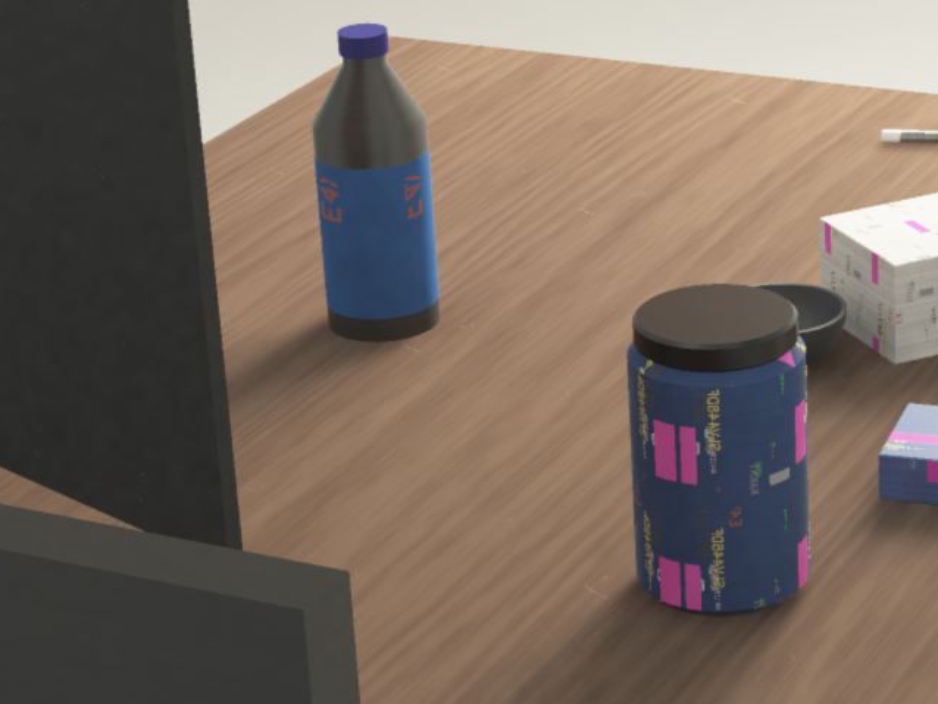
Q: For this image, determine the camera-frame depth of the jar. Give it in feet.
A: About 4.9 ft
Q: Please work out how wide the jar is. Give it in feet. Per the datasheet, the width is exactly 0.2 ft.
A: 0.2 ft
